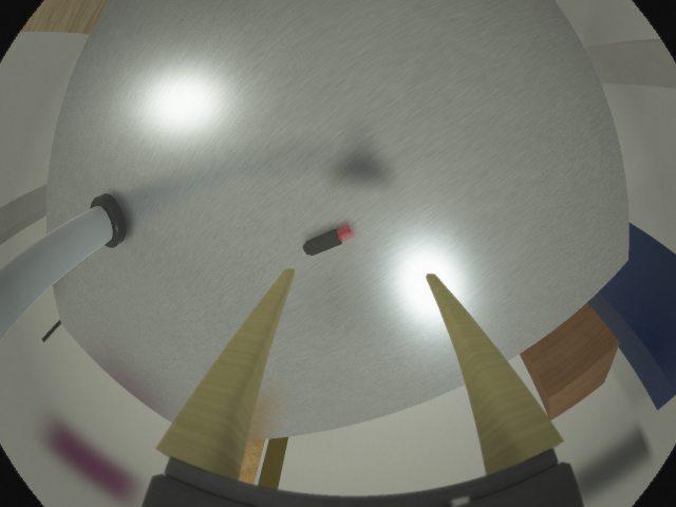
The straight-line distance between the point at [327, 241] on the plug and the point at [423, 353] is 0.237m.
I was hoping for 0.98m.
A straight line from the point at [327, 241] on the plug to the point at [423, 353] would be 0.237m long.
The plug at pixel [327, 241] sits 0.247m from the camera.
